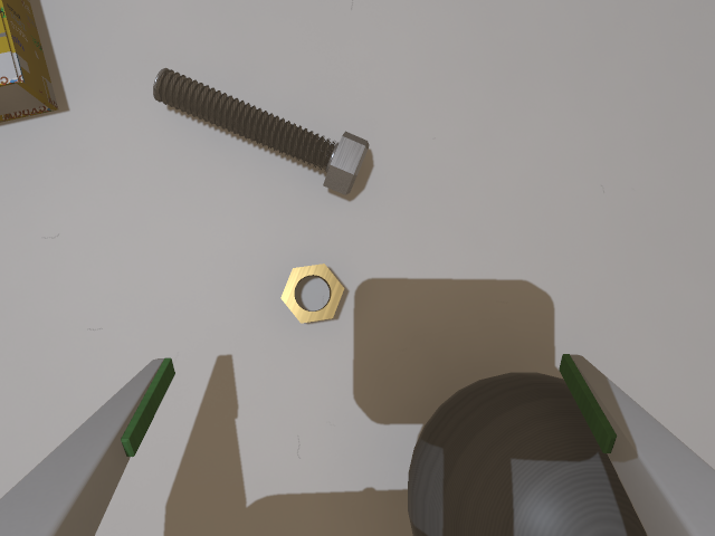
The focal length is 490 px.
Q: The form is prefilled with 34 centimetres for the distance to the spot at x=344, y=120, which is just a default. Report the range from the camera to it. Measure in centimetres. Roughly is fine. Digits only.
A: 18
